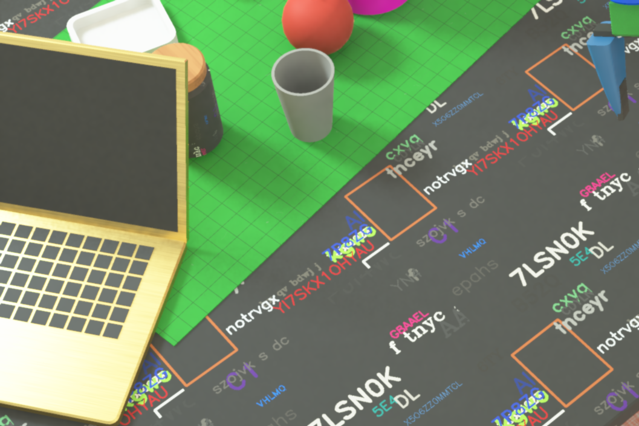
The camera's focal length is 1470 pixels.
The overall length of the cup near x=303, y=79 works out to 0.1 metres.
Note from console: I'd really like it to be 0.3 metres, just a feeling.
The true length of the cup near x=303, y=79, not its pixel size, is 0.1 metres.
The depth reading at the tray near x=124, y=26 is 1.7 metres.
